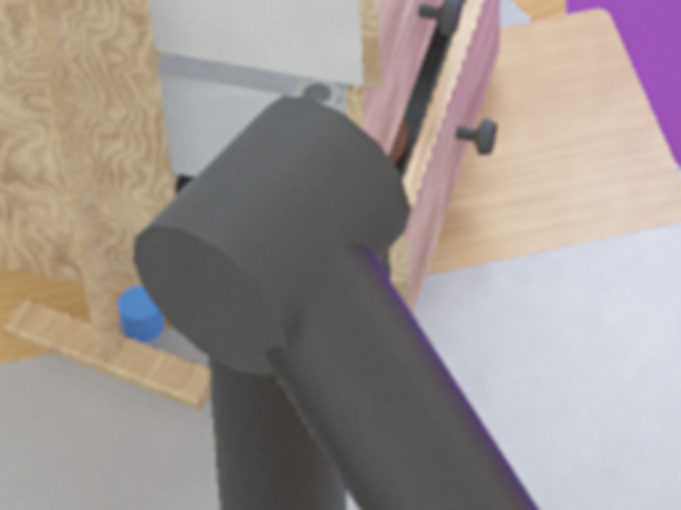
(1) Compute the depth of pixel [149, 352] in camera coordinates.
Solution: Roughly 175cm from the viewpoint.
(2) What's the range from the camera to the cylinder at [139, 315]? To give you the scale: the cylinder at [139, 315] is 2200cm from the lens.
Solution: That 2200cm doesn't fit this picture. I'd estimate 175cm.
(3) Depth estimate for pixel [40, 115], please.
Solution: It's roughly 168cm from the lens.
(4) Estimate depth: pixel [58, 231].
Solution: Pixel [58, 231] sits about 177cm away.
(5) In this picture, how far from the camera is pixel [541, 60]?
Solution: Estimated at 193cm.
